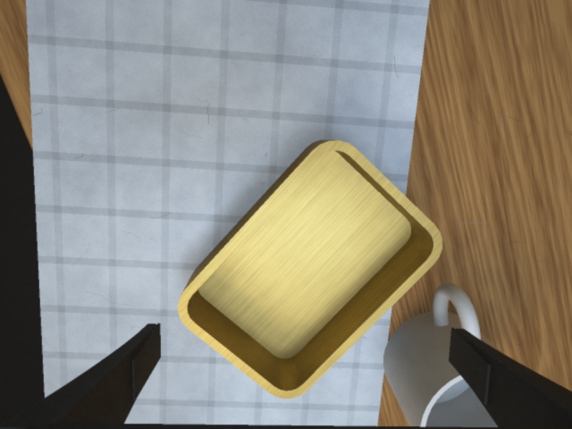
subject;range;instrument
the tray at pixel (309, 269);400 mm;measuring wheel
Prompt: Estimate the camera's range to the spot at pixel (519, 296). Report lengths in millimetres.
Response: About 423 mm.

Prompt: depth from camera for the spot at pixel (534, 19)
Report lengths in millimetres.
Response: About 371 mm.

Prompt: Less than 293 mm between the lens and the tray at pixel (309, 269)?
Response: No.

